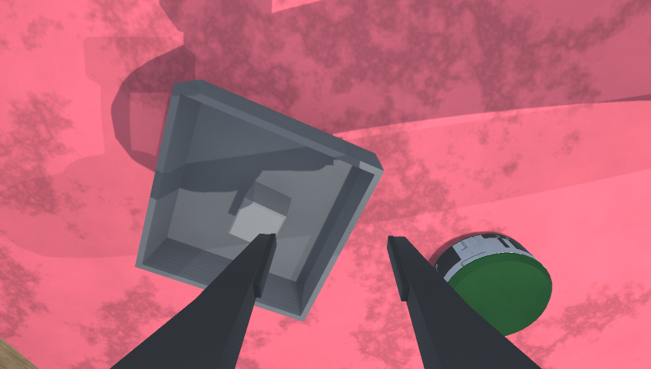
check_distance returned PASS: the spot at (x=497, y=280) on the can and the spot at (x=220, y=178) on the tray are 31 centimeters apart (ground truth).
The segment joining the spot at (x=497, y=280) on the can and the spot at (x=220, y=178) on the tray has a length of 31 centimeters.
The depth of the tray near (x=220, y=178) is 31.4 centimeters.
